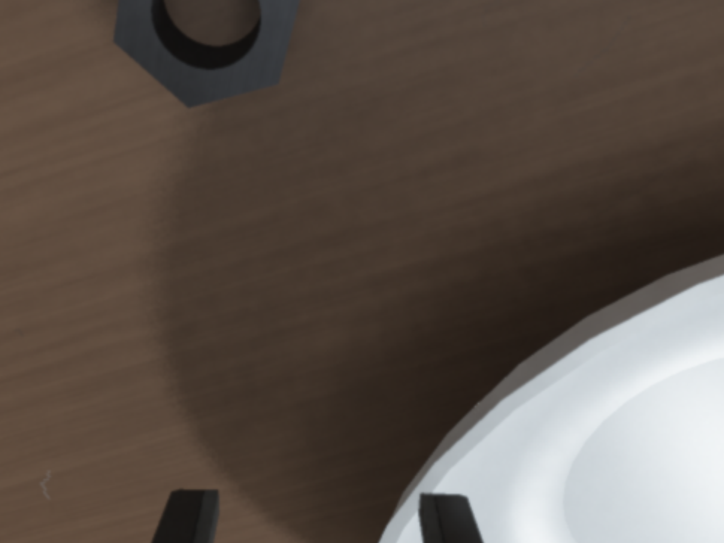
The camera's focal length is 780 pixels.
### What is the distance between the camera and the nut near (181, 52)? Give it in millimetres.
Roughly 121 mm

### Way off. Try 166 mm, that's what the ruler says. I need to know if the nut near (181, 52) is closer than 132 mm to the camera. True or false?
False

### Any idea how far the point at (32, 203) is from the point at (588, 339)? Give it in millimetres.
Roughly 139 mm

